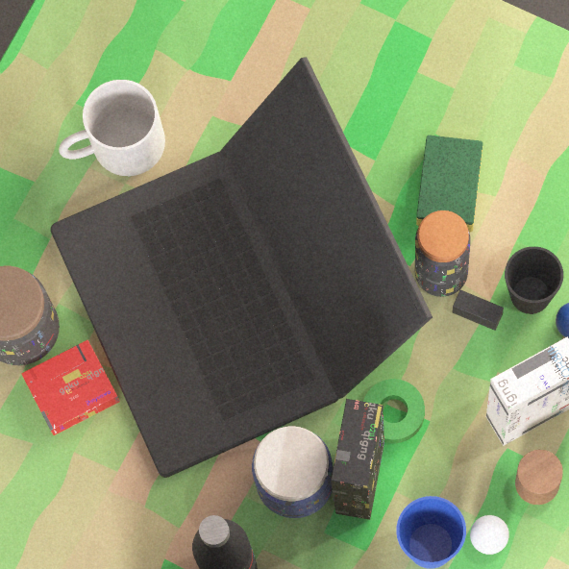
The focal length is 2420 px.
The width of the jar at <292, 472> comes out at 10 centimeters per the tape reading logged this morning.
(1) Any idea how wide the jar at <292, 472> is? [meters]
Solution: 0.1
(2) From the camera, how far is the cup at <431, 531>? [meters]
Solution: 3.12
